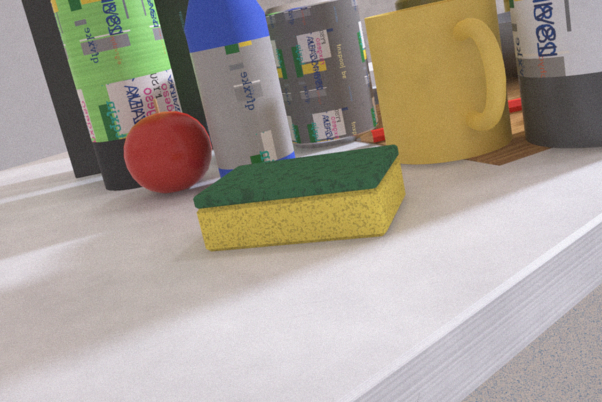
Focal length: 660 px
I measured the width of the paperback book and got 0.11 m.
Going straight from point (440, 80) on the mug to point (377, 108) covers 0.264 m.
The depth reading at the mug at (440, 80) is 0.379 m.
